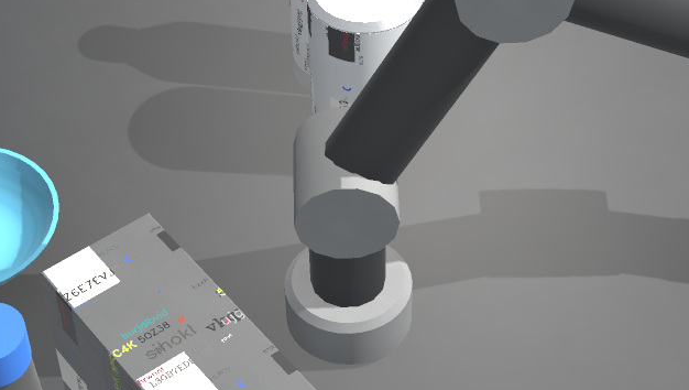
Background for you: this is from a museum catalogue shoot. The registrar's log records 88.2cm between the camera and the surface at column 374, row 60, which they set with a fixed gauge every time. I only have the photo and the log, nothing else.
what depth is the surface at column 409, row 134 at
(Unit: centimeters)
about 76.3cm
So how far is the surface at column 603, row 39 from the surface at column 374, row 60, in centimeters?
about 18.9cm
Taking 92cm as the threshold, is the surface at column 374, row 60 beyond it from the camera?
no
